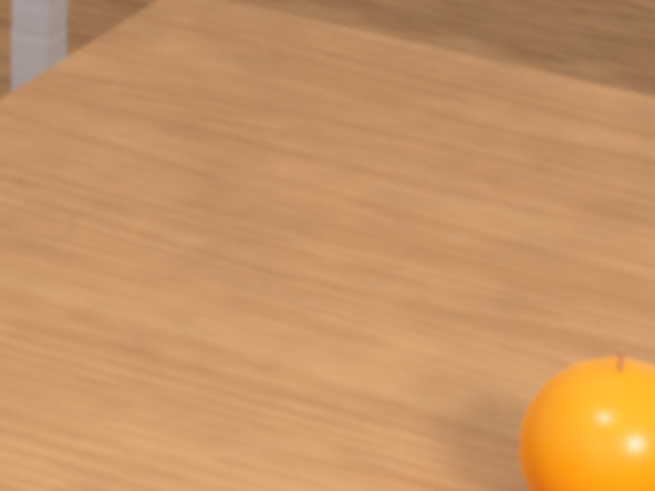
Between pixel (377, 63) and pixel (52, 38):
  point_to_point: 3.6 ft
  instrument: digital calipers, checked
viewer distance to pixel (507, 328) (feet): 6.5
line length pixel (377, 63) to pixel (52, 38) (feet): 3.6
